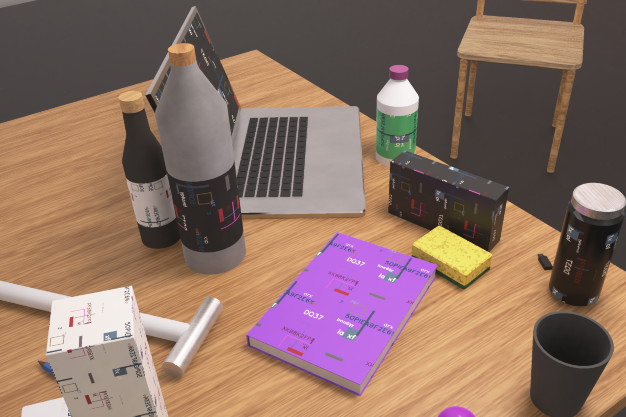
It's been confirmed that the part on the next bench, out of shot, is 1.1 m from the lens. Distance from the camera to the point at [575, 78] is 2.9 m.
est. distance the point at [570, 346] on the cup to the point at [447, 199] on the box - 0.25 m
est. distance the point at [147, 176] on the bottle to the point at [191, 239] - 0.09 m
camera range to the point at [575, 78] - 2.9 m
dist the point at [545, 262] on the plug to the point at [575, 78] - 2.38 m
